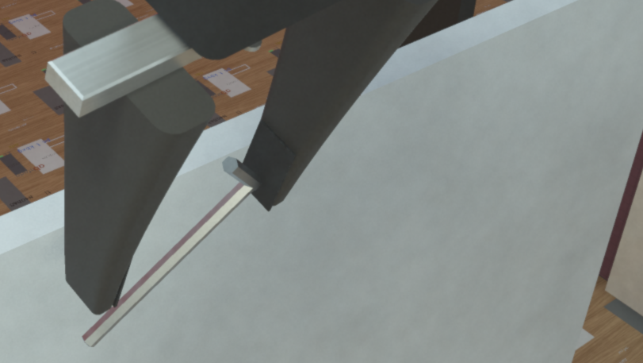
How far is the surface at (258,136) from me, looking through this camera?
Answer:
319 mm
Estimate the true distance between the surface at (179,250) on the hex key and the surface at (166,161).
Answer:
102 mm
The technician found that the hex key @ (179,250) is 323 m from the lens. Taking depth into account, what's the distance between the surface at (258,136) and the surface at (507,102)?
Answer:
310 mm
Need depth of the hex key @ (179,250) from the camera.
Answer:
I think there's been a mix-up: it looks like 323 mm, not 323 m.
